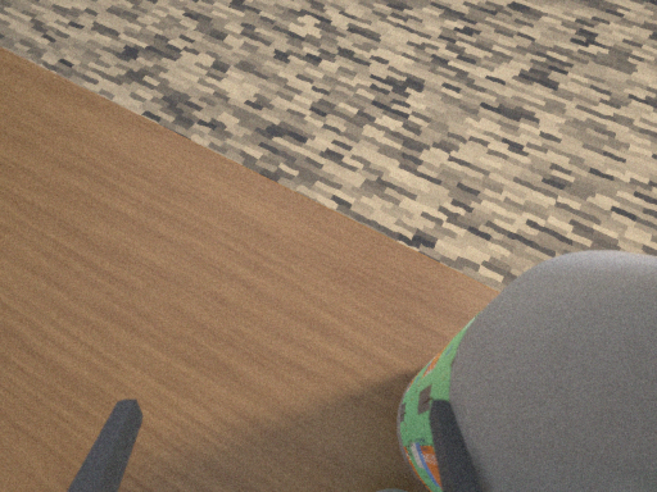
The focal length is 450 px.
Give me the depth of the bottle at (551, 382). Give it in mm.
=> approximately 77mm
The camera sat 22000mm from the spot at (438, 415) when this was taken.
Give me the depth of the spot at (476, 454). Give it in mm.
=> approximately 94mm
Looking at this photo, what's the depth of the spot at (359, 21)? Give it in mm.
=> approximately 1425mm
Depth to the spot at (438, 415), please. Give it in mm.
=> That 22000mm doesn't fit this picture. I'd estimate 104mm.
